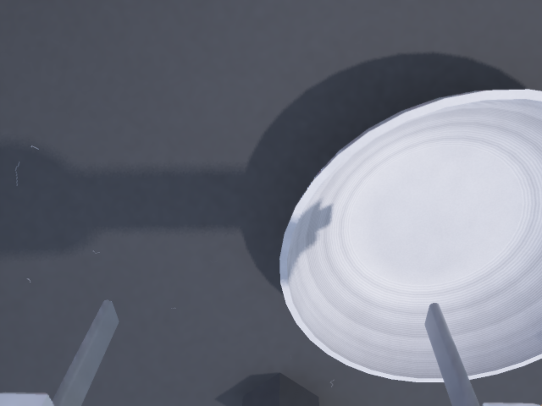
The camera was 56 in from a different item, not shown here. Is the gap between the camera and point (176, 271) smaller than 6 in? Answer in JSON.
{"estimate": false}

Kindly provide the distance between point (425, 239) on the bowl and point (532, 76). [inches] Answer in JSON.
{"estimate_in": 3.3}

